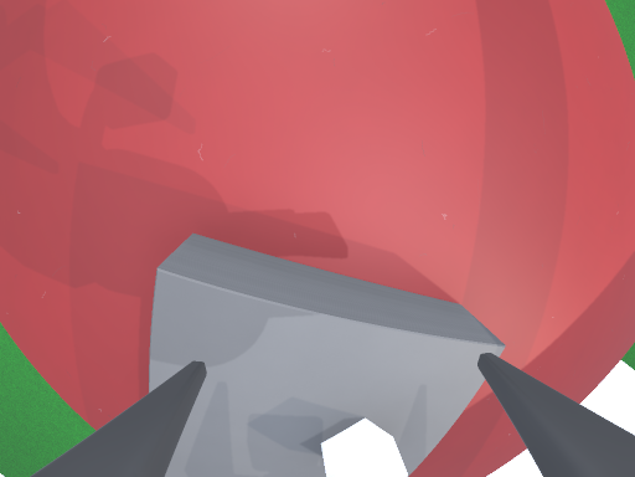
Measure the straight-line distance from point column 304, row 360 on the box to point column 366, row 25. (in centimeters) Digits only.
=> 18.8
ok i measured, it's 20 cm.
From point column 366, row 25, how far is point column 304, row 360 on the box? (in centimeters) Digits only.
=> 20
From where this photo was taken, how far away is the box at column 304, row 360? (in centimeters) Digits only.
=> 14.1
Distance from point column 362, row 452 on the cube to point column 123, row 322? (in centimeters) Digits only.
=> 18.9
